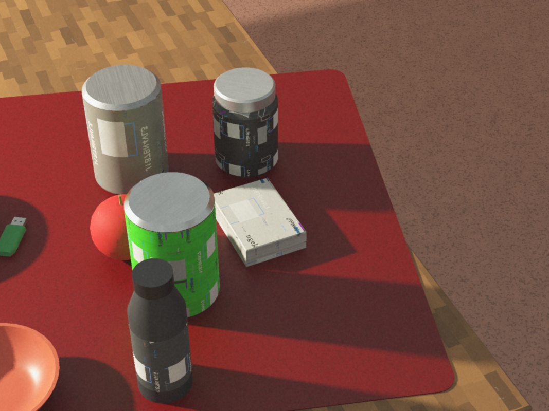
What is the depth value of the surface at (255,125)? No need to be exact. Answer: Around 37 inches
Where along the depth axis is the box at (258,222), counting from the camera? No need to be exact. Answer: Around 36 inches
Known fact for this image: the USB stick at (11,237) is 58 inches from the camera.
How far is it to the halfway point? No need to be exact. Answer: 29 inches
